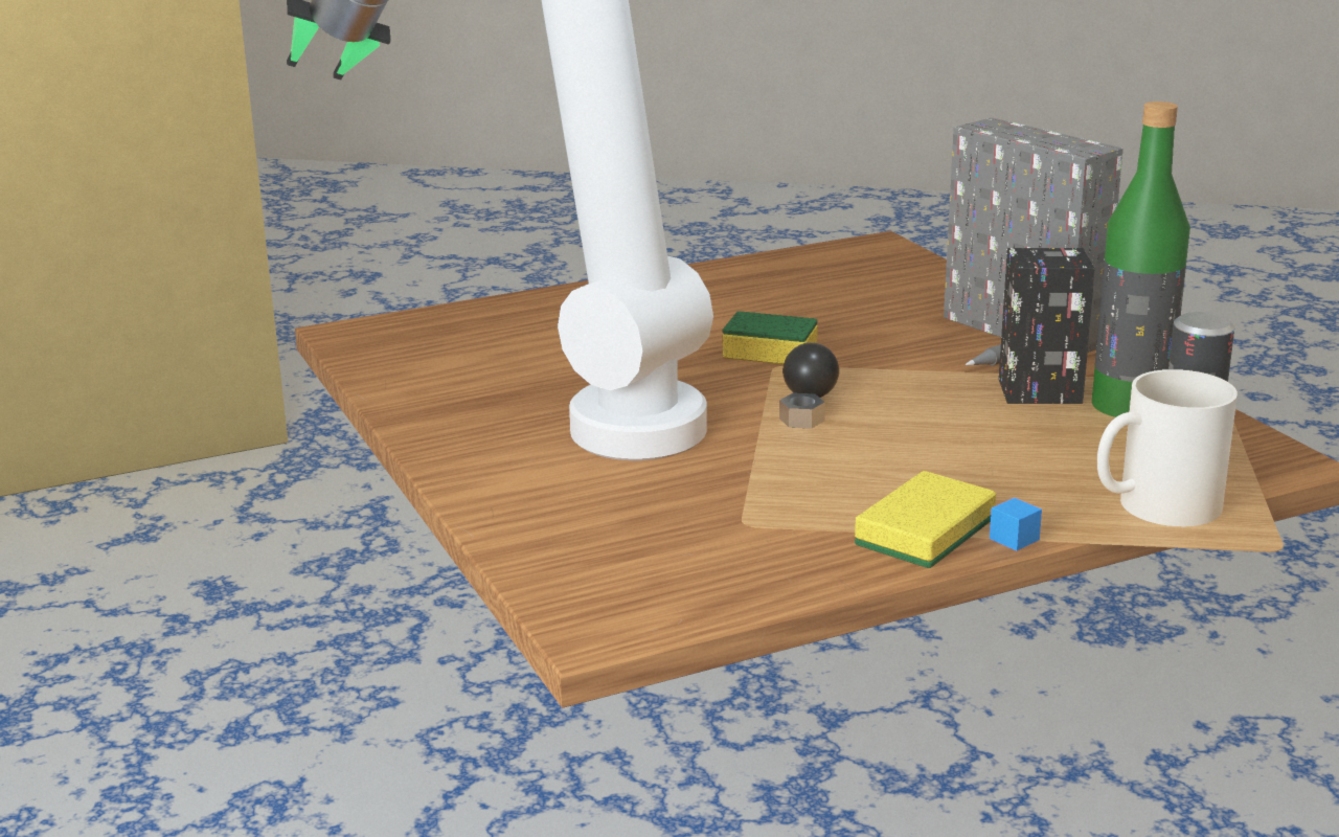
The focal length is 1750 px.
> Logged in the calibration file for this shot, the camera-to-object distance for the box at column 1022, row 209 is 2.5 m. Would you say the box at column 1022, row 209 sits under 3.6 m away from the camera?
Yes
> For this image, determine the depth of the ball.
Approximately 2.35 m
